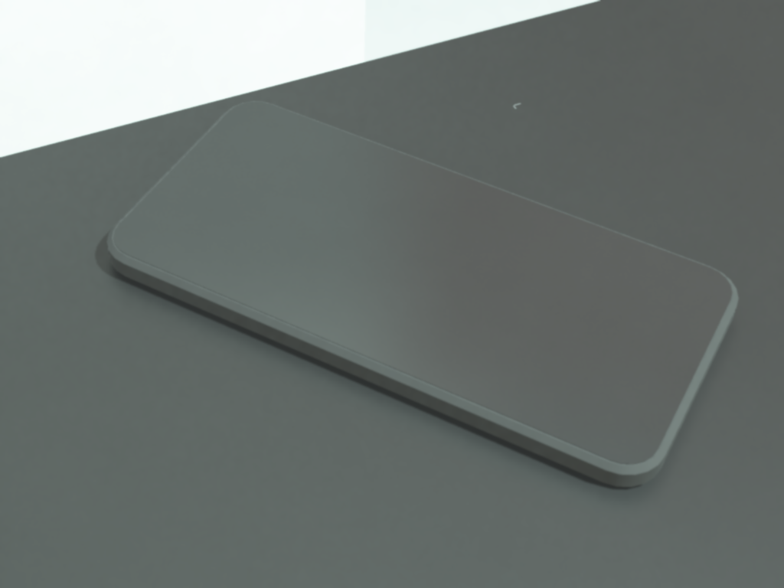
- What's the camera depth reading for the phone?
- 0.359 m
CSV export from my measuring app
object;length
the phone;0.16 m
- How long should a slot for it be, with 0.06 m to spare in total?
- 0.22 m
